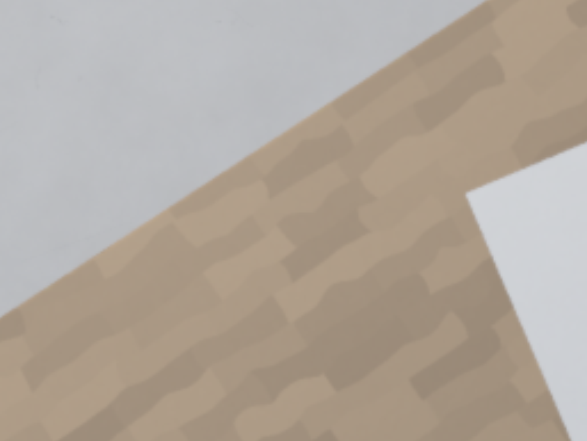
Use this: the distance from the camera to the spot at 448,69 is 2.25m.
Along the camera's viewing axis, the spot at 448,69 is 2.25m out.
